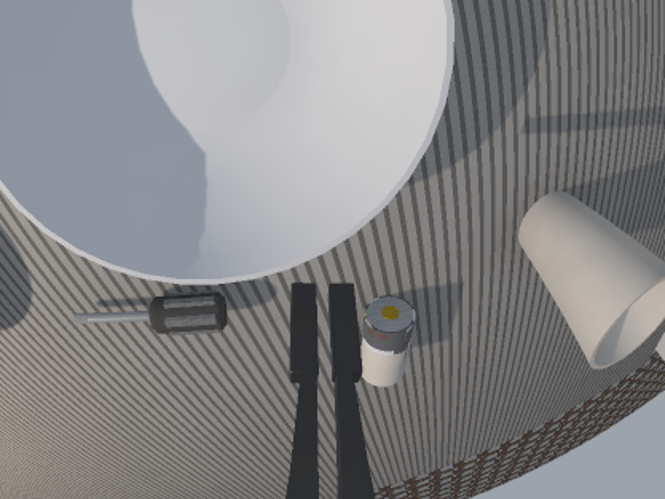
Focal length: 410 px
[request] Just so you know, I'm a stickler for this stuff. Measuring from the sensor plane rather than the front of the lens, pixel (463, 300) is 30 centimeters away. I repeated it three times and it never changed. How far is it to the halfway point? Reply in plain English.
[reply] It works out to 15 centimeters.
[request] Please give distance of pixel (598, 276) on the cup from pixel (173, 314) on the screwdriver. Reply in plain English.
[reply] Straight line: 24 centimeters.
